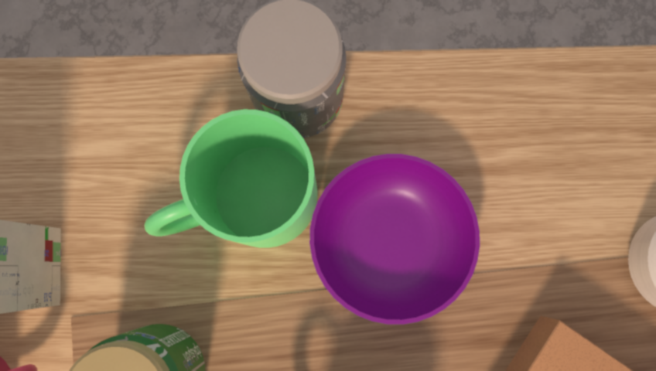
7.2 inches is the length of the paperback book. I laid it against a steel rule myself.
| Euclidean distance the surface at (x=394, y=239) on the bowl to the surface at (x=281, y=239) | 3.6 inches |
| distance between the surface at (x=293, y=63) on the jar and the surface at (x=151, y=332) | 7.5 inches |
